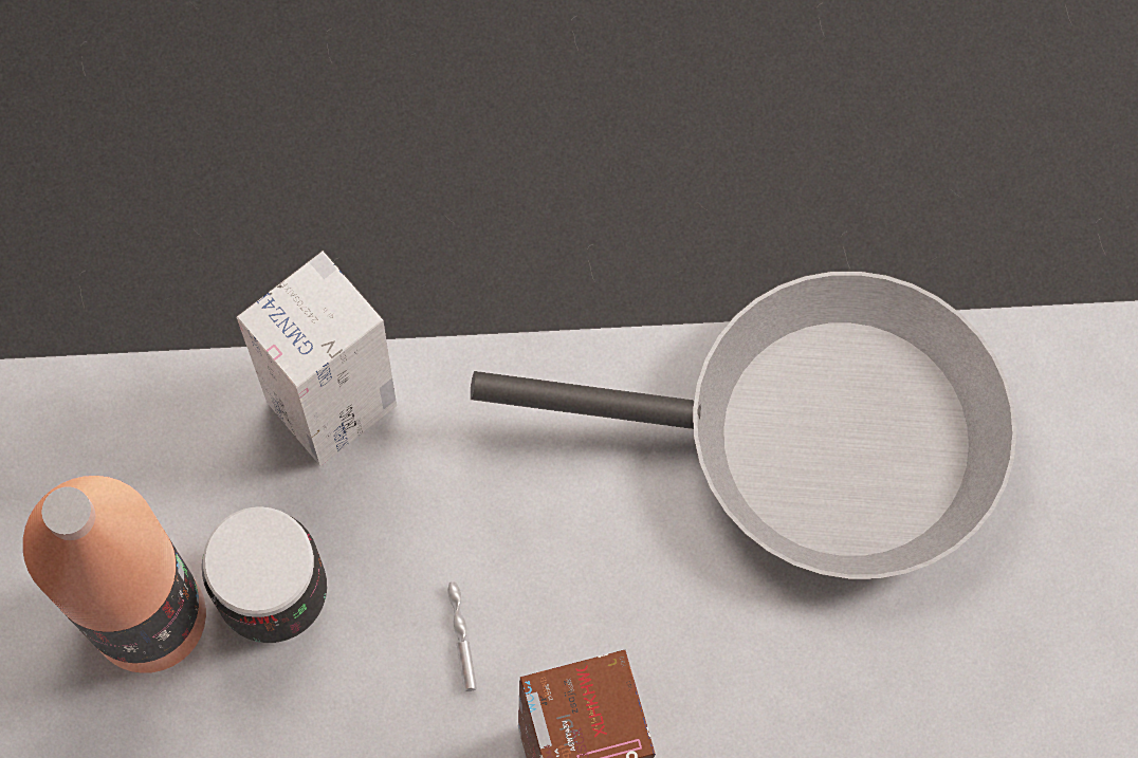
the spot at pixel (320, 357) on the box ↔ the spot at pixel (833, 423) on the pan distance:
0.42 metres
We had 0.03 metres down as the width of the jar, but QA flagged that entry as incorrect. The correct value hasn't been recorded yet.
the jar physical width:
0.08 metres
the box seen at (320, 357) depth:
1.45 metres
